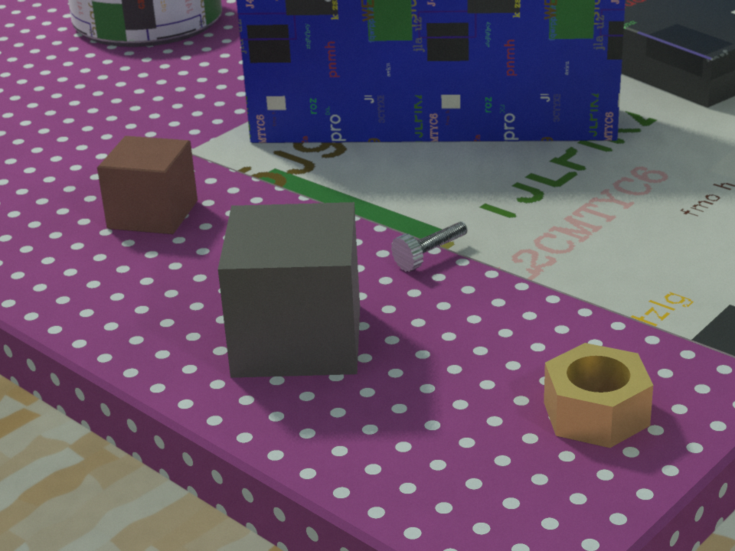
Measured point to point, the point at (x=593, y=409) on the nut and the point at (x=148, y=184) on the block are 22.3 centimeters apart.
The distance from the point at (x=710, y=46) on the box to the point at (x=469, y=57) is 12.8 centimeters.
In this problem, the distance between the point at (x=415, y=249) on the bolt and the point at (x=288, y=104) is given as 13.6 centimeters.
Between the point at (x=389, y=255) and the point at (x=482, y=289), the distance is 4.6 centimeters.
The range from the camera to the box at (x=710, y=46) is 67.7 centimeters.
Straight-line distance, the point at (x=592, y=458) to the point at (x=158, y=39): 41.8 centimeters.
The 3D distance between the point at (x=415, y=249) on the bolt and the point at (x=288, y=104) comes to 13.6 centimeters.
